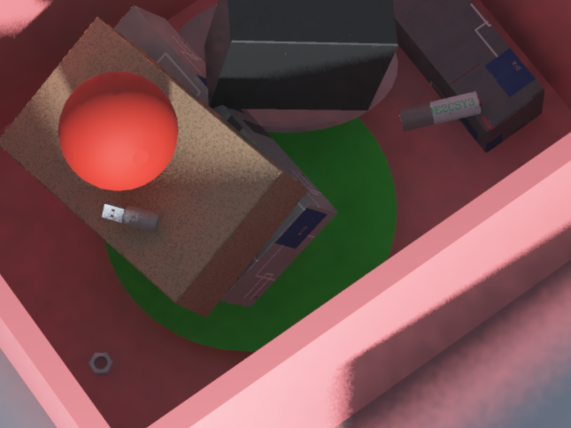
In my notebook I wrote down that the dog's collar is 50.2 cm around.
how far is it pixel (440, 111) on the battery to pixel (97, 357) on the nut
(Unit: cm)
26.3
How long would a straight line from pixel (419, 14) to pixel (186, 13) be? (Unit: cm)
15.9
